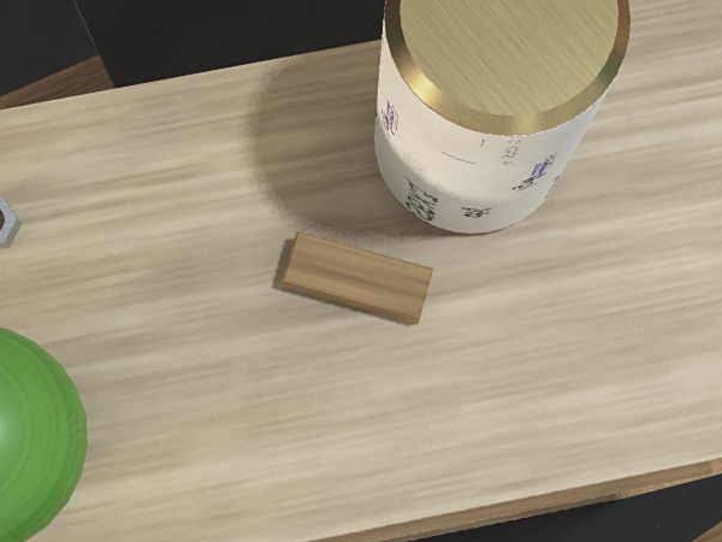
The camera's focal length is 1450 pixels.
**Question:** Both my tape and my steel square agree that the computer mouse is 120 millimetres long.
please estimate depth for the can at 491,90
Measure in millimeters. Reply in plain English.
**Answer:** The camera sees the can at 491,90 at a depth of 379 millimetres.

